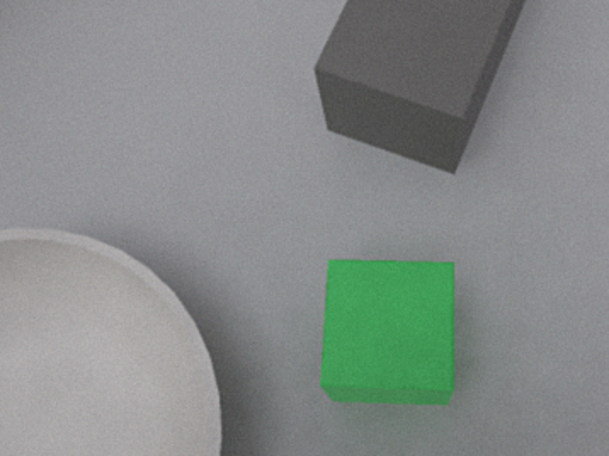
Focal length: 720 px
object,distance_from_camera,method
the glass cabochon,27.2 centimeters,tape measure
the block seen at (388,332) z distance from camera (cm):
17.8
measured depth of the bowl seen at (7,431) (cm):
21.3
